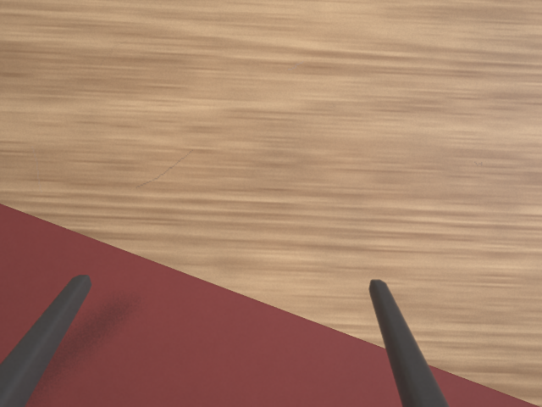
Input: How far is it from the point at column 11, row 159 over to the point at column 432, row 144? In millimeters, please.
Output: Close to 204 millimetres.
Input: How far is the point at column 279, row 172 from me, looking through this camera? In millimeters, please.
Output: I'd estimate 180 millimetres.
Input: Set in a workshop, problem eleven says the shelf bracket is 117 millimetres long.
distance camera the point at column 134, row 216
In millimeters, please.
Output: Around 178 millimetres.
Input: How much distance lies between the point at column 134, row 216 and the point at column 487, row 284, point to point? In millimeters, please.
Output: Around 175 millimetres, point to point.
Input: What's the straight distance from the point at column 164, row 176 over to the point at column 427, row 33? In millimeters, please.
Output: I get 147 millimetres.
